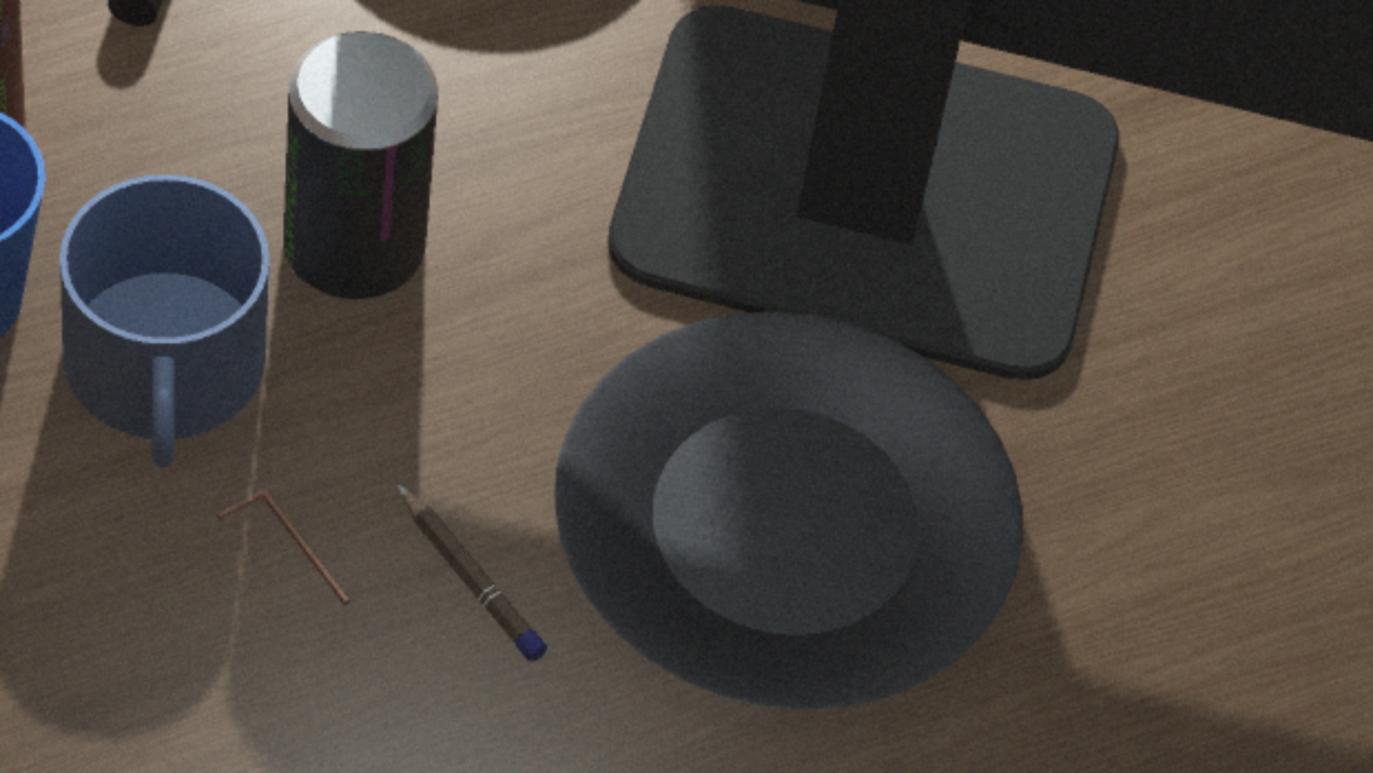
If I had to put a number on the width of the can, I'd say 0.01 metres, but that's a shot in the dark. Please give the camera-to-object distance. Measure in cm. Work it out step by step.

True size ~ 6.5 cm
Endpoints: (285, 162), (431, 168)
Apparent size = sqrt((431 - 285)**2 + (168 - 162)**2) = 146 px
Focal length ~ 4390 px
Distance = focal length * true size / apparent size = 4390 * 6.5 / 146 = 195.4 cm
